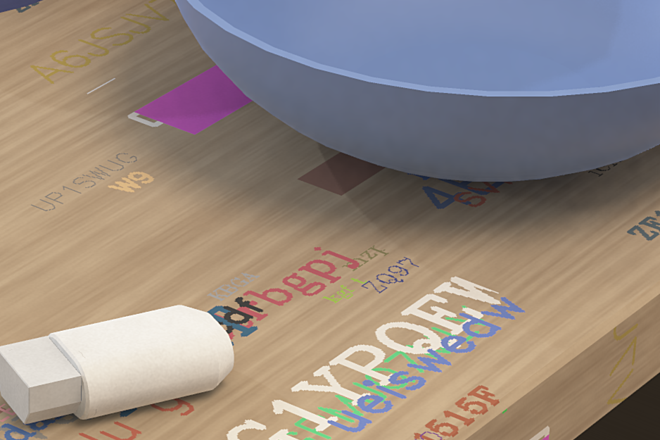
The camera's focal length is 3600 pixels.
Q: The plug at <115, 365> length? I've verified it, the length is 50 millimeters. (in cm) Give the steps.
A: True span = 5.0 cm (given)
So the length is 5.0 cm.
